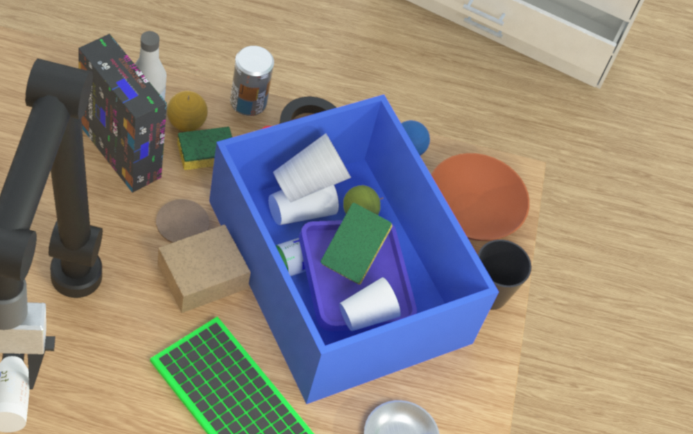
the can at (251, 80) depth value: 230 centimetres
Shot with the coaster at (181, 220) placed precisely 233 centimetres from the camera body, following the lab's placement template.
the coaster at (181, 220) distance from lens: 233 centimetres
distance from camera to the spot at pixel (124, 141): 226 centimetres
